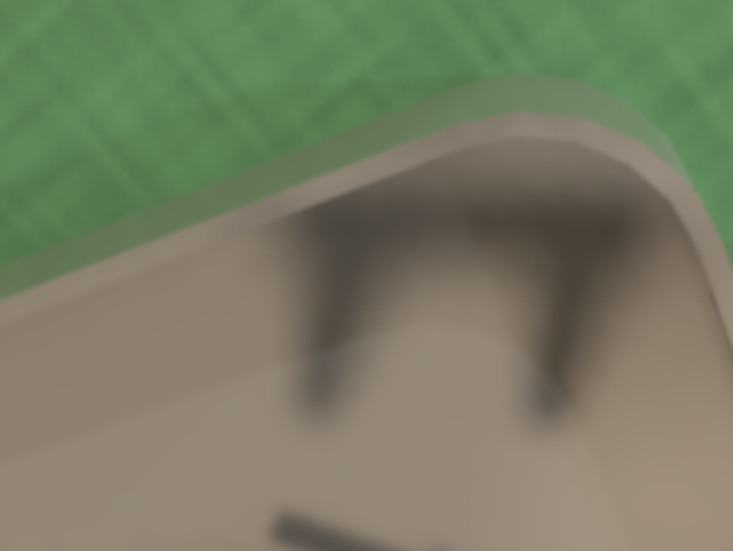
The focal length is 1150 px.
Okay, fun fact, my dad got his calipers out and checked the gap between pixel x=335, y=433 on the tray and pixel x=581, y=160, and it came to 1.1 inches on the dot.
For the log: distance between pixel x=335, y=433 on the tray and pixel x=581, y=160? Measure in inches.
1.1
